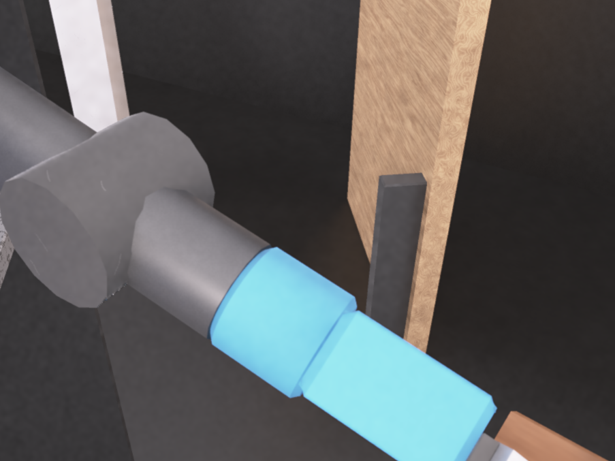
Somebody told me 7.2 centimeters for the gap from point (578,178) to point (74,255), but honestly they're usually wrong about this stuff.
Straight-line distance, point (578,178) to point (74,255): 243.8 centimeters.
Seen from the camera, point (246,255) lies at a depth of 25.7 centimeters.
